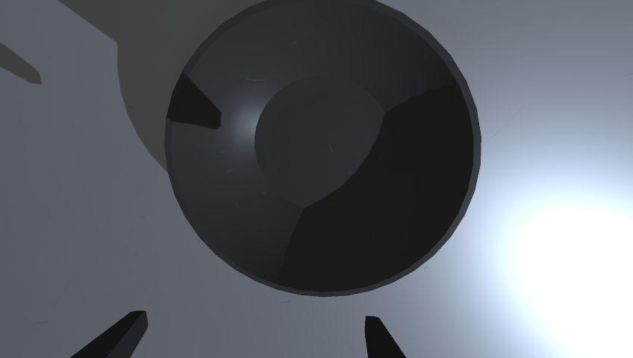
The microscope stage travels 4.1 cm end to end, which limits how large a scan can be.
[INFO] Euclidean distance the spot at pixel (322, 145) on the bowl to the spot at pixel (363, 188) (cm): 3.3
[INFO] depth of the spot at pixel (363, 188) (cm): 18.8
